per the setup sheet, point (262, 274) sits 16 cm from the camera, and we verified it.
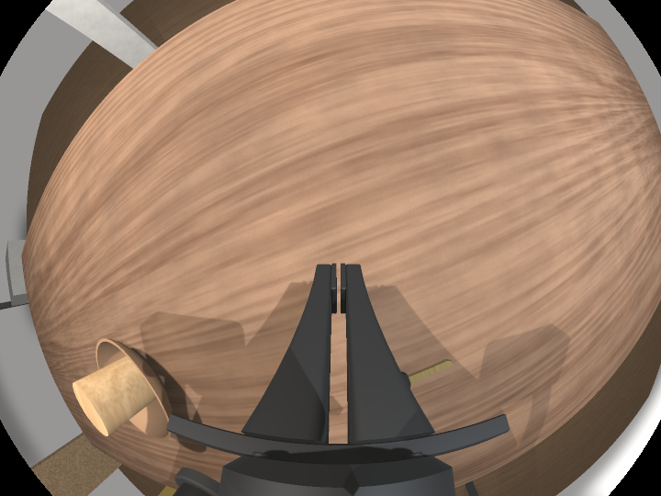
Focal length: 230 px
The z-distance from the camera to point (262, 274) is 16 cm.
